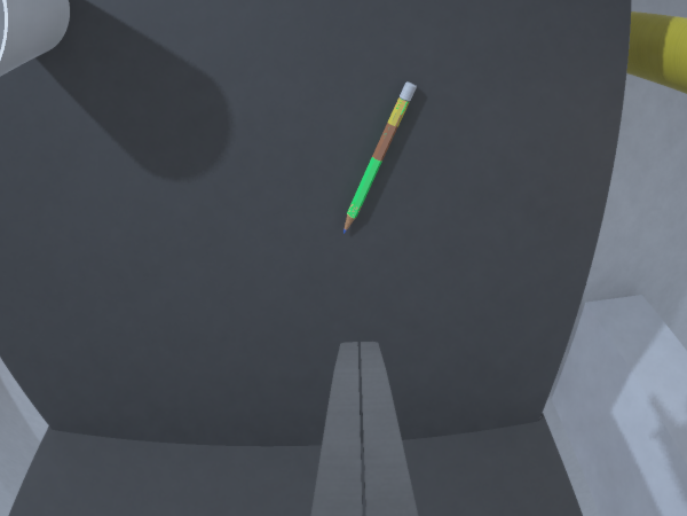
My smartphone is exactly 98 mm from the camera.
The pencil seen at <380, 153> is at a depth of 323 mm.
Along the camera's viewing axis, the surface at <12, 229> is 361 mm out.
